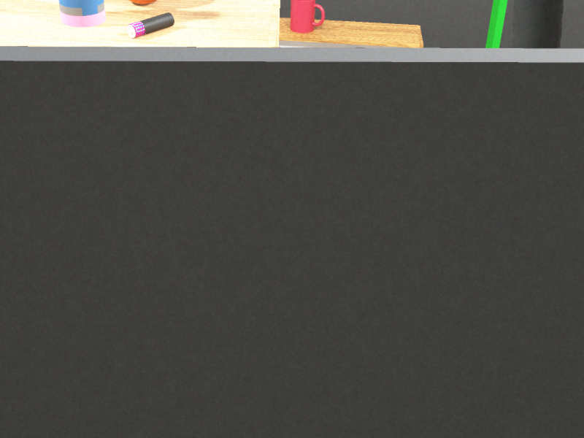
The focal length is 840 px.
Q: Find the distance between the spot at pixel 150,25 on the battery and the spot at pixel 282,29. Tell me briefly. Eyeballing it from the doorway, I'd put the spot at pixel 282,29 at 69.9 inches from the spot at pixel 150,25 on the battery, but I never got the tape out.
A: Around 58.5 inches.
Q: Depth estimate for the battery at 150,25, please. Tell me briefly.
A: Close to 42 inches.
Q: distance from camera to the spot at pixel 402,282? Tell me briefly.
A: It's 20.4 inches away.
